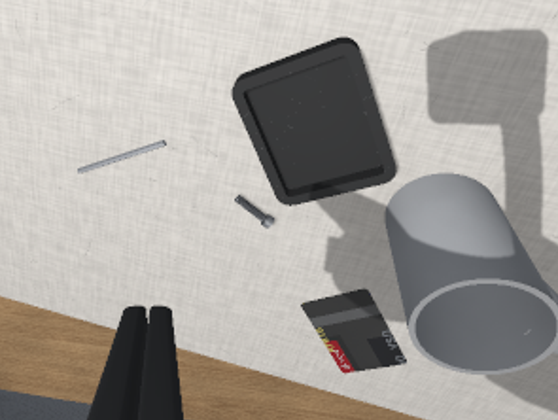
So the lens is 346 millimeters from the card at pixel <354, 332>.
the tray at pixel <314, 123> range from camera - 253 millimeters
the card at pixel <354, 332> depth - 346 millimeters
